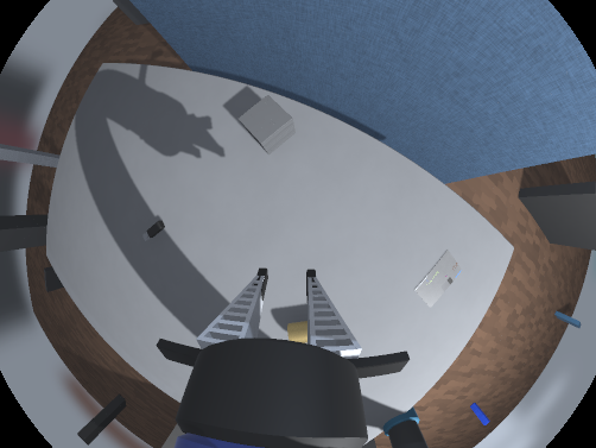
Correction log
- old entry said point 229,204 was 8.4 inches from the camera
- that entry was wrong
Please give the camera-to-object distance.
11.4 inches from the camera.

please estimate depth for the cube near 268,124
It's about 9.1 inches away.

